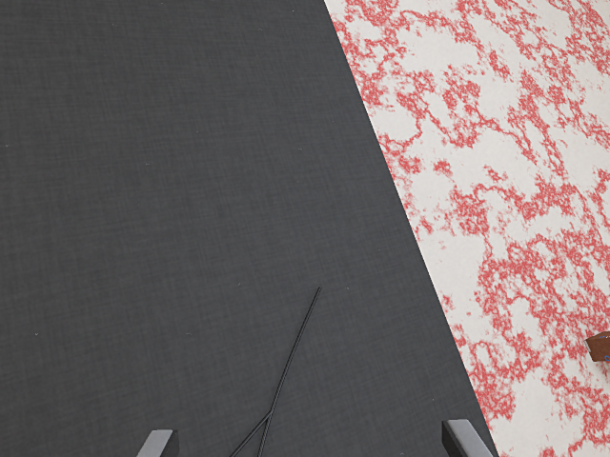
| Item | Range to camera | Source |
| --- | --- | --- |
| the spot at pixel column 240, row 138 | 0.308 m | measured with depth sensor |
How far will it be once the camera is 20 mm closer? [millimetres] 288
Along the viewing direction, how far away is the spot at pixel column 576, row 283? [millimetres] 1248
